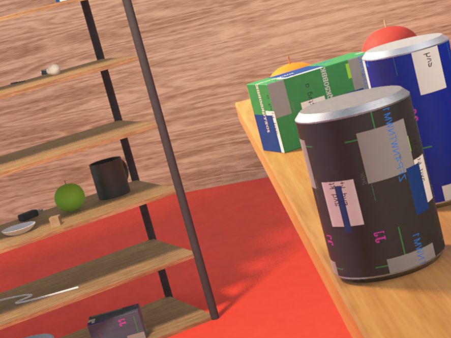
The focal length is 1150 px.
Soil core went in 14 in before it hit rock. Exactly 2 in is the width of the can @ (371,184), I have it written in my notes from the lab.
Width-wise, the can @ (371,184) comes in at 2 in.
